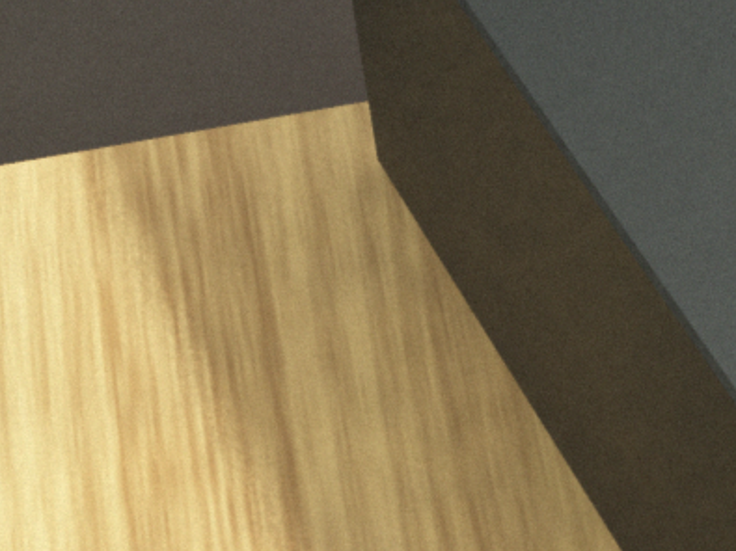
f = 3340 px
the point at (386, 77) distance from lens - 43.5cm
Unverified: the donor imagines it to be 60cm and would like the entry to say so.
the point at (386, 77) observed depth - 43.5cm
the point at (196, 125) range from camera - 68.4cm
